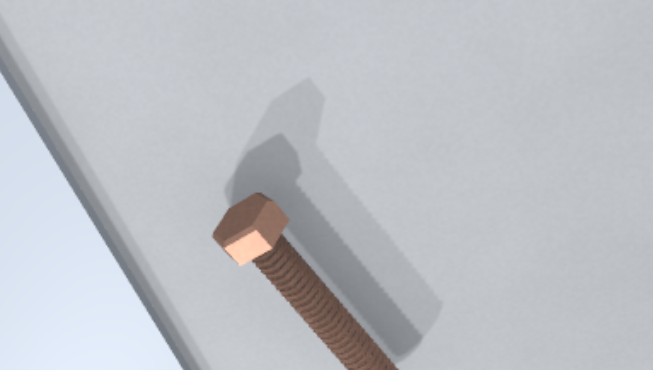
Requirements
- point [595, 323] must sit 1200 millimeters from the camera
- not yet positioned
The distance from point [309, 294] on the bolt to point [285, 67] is 33 millimeters.
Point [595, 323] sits 146 millimeters from the camera.
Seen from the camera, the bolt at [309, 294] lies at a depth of 135 millimeters.
